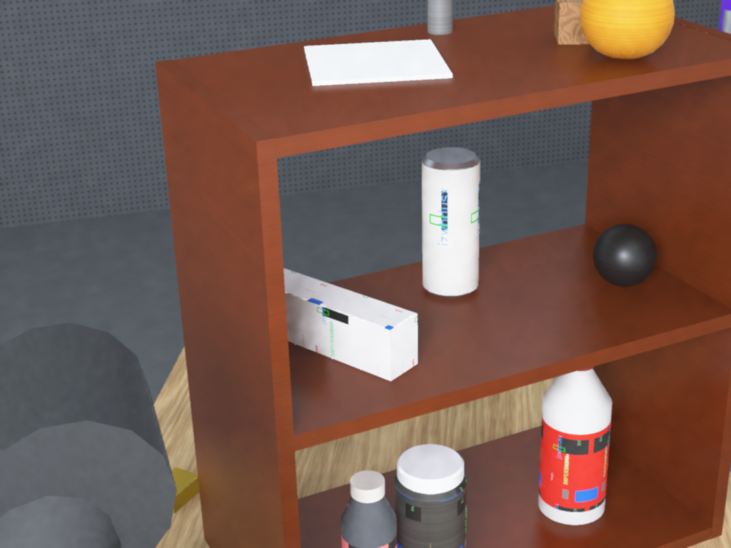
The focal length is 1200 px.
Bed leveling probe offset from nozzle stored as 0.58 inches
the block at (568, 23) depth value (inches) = 39.9
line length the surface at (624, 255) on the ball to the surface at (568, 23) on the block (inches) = 8.9
